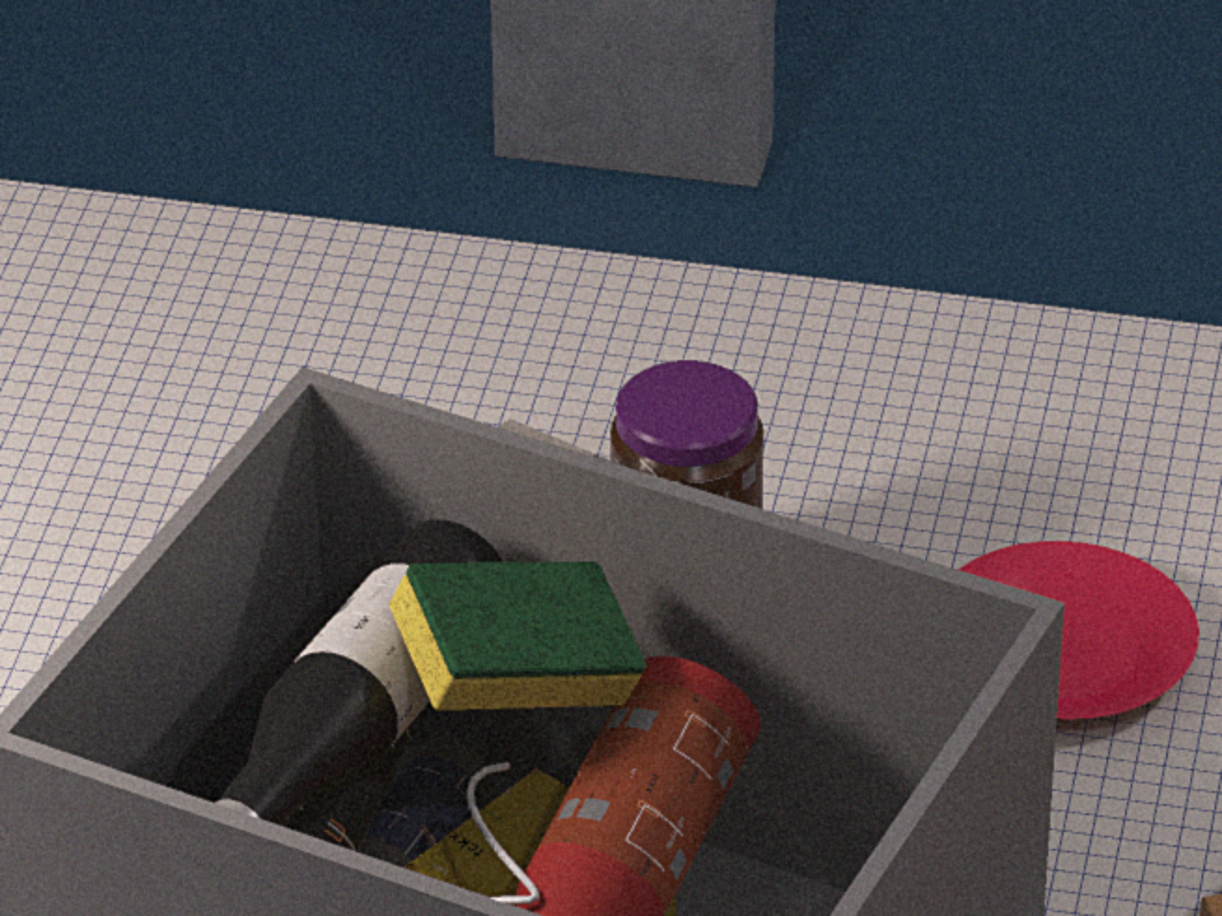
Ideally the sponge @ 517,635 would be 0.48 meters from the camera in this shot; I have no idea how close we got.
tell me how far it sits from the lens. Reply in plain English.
Seen from the camera, the sponge @ 517,635 lies at a depth of 2.52 meters.
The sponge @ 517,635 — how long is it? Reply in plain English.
The overall length of the sponge @ 517,635 works out to 0.11 meters.
